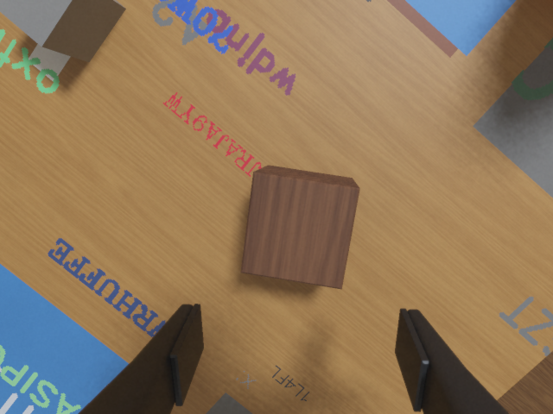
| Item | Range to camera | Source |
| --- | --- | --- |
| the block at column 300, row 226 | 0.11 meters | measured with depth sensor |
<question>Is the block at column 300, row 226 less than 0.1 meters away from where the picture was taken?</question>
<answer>No</answer>
